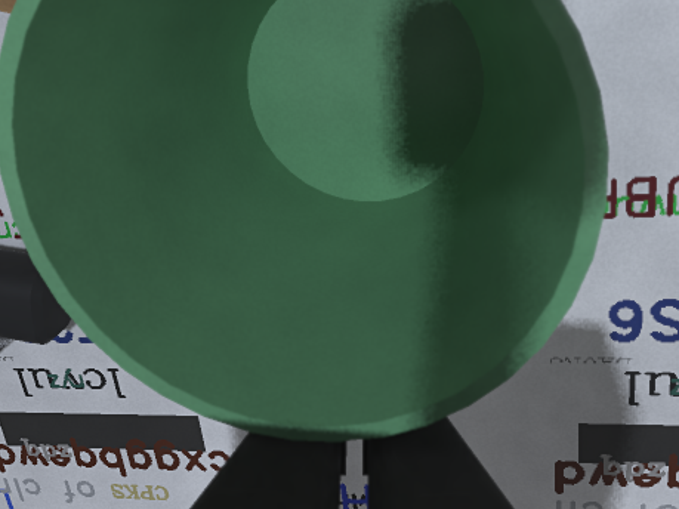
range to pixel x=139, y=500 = 0.25 m
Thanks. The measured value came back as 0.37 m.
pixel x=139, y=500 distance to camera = 0.37 m
